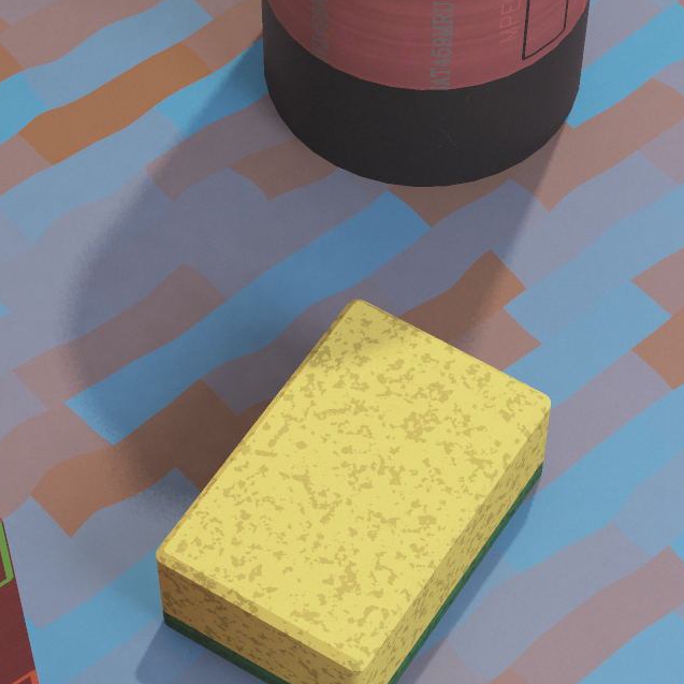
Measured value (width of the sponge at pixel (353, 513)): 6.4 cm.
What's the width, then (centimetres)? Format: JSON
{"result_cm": 6.4}
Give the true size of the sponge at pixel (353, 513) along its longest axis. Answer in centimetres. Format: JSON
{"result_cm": 9.2}
